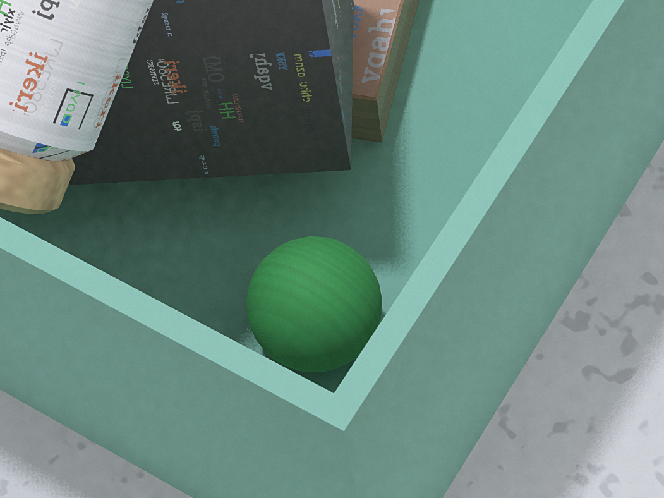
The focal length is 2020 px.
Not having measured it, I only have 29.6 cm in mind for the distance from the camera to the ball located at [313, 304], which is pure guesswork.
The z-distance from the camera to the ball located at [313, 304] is 57.2 cm.
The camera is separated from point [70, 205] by 63.9 cm.
